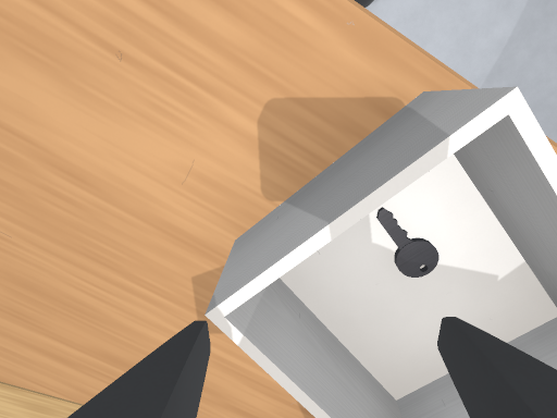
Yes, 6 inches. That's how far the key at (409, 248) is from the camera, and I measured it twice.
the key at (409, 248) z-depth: 6 inches
